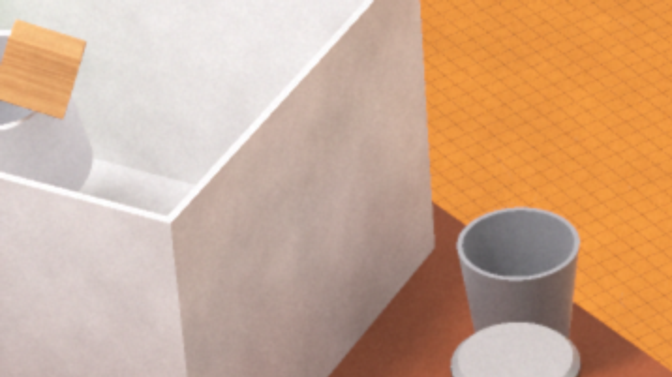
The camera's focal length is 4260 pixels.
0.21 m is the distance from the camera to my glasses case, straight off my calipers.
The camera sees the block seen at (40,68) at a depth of 2.5 m.
